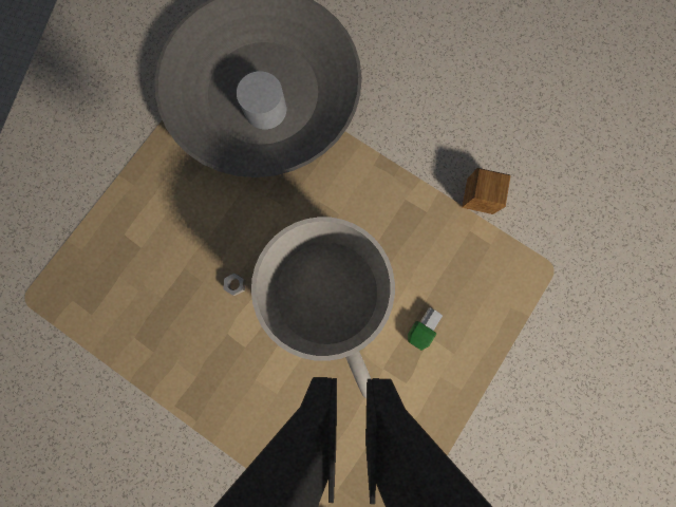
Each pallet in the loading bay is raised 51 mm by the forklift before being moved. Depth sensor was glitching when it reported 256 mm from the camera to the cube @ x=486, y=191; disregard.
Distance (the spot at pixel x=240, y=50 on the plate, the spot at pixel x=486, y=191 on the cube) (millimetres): 257
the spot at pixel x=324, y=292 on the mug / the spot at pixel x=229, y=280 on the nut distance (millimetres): 81
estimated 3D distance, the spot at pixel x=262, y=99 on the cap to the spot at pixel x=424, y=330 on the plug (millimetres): 232
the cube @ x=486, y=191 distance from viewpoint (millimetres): 305
